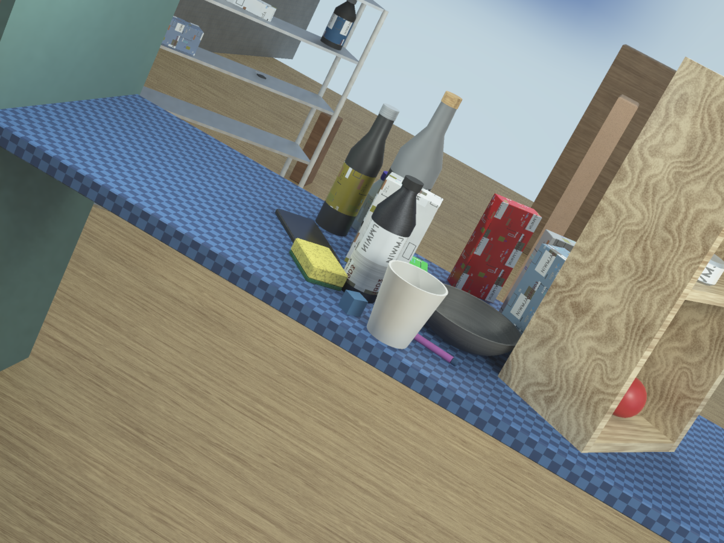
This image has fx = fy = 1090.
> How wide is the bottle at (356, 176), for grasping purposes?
0.06 m
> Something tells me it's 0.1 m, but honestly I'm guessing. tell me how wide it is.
0.06 m
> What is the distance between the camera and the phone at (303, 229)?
1.76 m
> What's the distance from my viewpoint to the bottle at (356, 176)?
1.81 m
